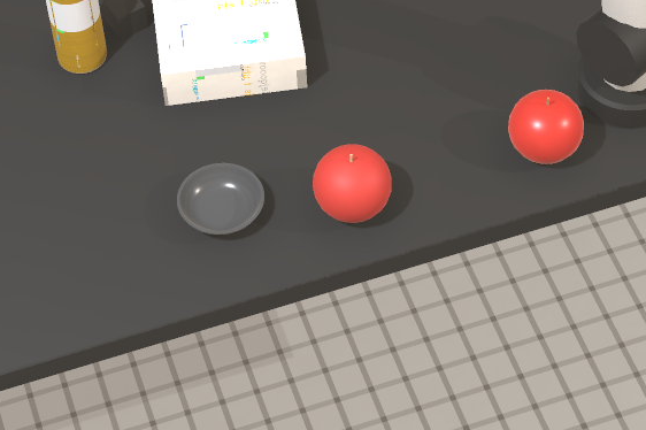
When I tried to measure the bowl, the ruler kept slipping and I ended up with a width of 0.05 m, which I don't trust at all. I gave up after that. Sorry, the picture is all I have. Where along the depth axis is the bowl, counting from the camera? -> 2.02 m.
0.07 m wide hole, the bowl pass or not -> No.
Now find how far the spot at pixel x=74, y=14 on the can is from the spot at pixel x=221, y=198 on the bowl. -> 0.24 m.
